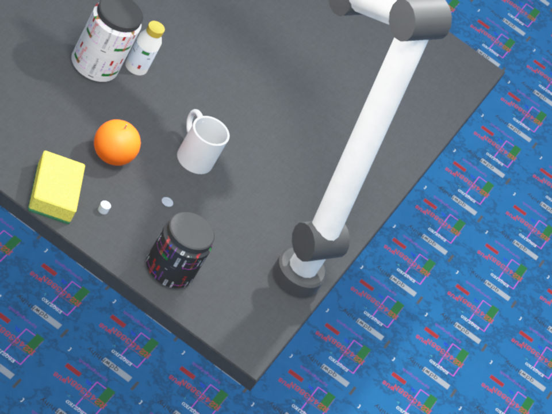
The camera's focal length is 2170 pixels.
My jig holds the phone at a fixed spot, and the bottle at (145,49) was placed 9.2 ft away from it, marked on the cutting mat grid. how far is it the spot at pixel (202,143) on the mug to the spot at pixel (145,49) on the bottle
Straight line: 0.5 ft.

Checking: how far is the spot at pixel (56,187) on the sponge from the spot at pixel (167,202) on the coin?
Straight line: 0.5 ft.

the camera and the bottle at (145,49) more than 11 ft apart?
no

